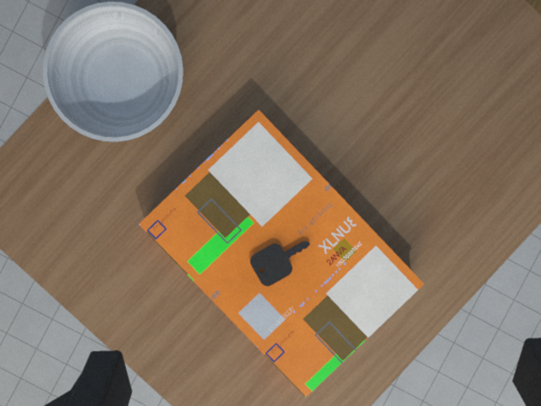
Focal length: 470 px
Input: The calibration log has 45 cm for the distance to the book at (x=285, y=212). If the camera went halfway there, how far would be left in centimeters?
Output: 22.5 cm
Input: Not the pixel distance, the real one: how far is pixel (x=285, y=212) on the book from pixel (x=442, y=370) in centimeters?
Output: About 23.5 cm
